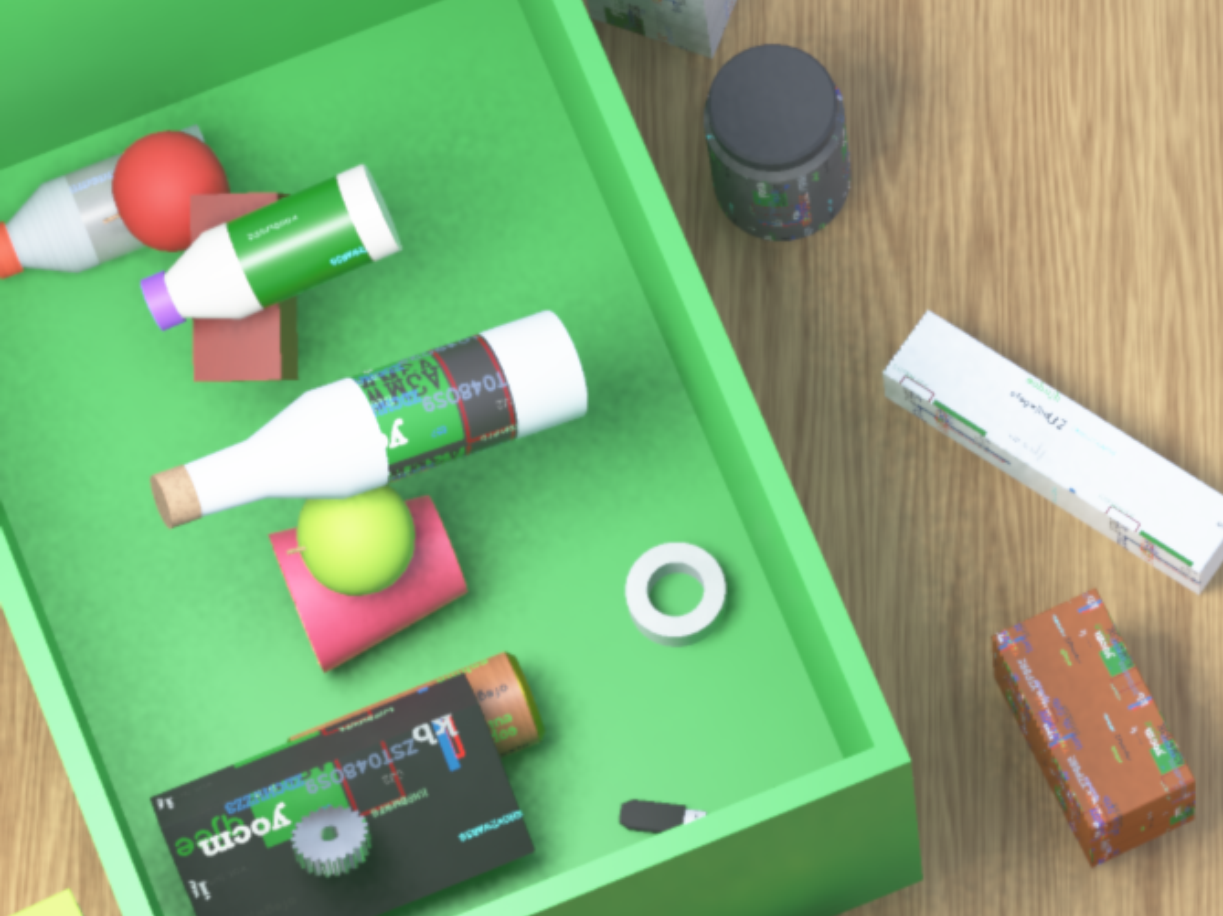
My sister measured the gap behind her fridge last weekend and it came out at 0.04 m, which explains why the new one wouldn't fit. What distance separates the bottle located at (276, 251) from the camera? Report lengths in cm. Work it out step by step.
True span: about 13.8 cm
Opposite edges: (149, 306), (384, 206)
Apparent span = sqrt((384 - 149)^2 + (306 - 206)^2) = 255 px
Focal length: about 6830 px
Distance from the camera = focal length * true span / apparent span = 6830 * 13.8 / 255 = 369.6 cm
